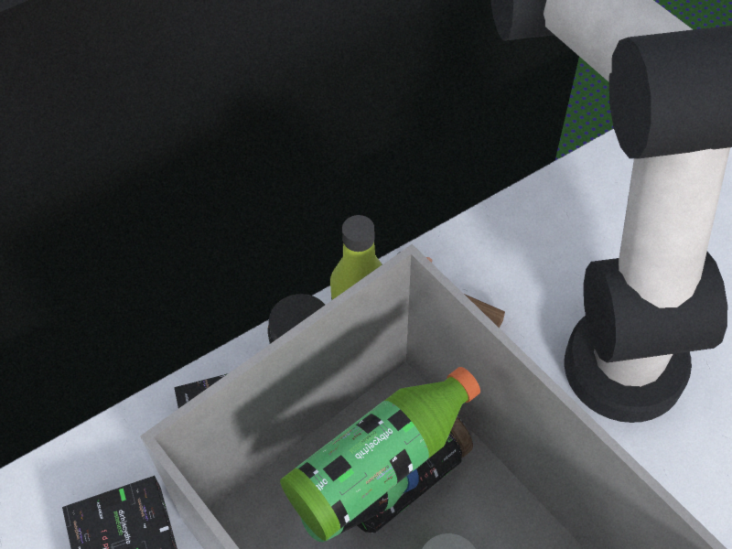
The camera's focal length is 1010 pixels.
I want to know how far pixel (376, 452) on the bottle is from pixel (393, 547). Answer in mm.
Around 209 millimeters.
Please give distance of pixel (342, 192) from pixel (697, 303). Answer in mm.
Around 616 millimeters.
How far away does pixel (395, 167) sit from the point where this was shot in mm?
Around 1469 millimeters.
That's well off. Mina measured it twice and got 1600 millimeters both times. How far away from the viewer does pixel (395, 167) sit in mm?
1600 millimeters.
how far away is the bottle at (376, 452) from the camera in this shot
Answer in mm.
Around 913 millimeters.
